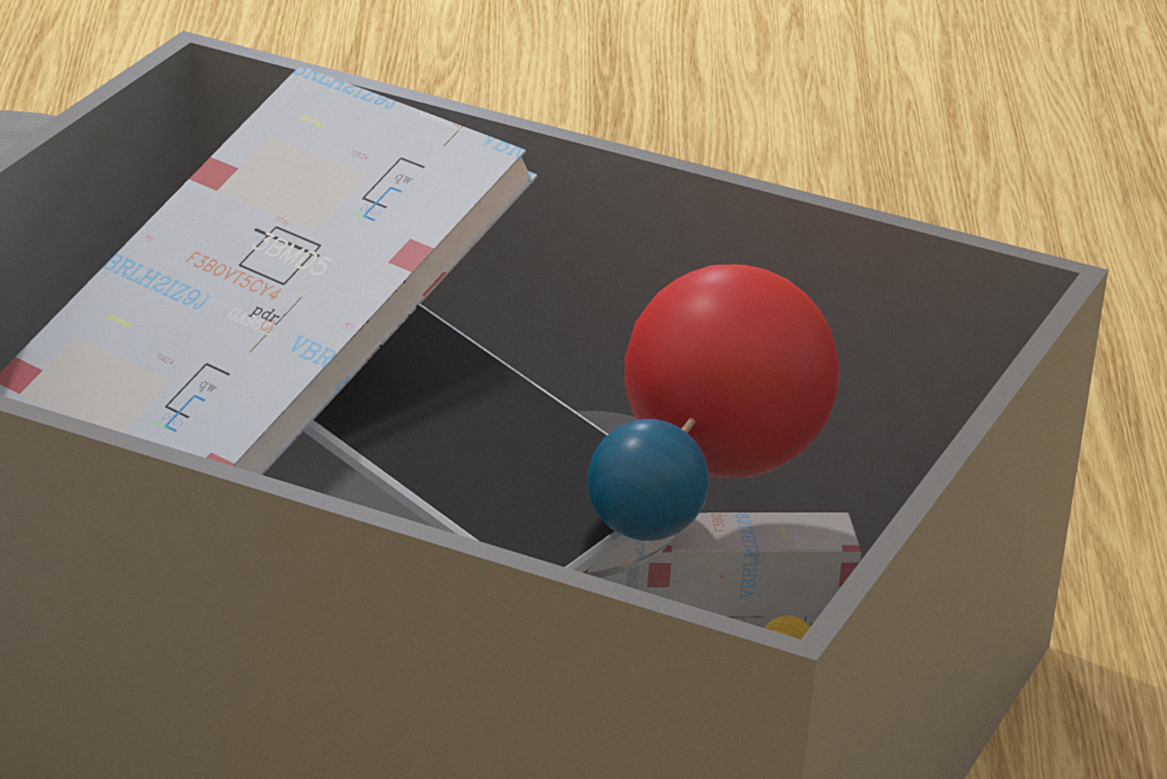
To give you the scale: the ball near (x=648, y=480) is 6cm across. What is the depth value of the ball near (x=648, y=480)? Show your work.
Real size ≈ 6.0 cm (given)
Opposite edges: (588, 479), (708, 479)
Apparent size = 708 - 588 = 120 px
Focal length ≈ 3510 px
Distance from the camera = focal length · real size / apparent size = 3510 · 6.0 / 120 = 175.5 cm
